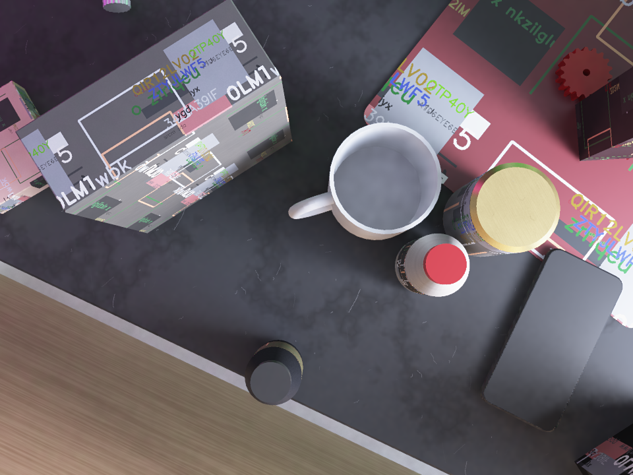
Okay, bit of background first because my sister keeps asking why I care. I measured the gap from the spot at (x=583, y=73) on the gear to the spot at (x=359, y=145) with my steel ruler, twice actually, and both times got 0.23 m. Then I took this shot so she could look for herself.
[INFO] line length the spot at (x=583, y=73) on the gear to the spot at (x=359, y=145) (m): 0.23
